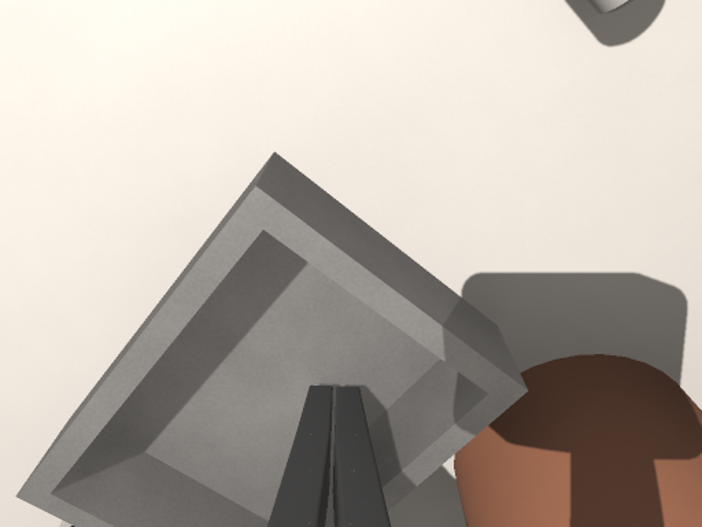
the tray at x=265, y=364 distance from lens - 15 centimeters.
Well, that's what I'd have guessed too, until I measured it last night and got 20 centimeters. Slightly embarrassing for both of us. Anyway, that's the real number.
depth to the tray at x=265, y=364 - 20 centimeters.
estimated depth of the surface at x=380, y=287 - 15 centimeters.
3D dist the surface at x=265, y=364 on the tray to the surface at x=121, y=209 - 7 centimeters.
